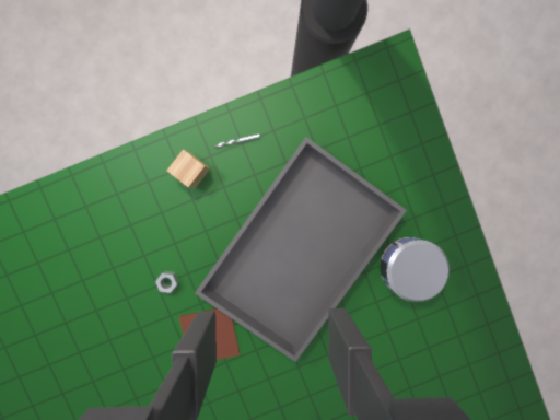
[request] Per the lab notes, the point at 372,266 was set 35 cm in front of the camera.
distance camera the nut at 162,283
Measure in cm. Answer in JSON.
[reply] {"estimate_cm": 34}
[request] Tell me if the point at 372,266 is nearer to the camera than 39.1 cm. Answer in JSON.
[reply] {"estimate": true}
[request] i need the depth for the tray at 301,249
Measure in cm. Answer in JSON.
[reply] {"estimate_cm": 34.4}
